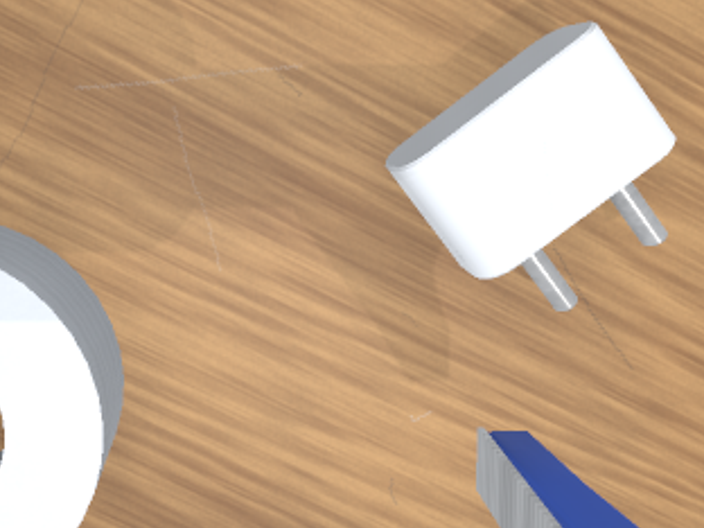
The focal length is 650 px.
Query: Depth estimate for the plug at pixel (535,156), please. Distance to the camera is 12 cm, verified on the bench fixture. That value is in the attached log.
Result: 12 cm
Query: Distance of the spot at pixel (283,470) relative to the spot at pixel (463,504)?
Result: About 4.1 cm
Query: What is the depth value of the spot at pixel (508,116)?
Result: About 11.7 cm
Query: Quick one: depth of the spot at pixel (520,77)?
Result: About 11.9 cm
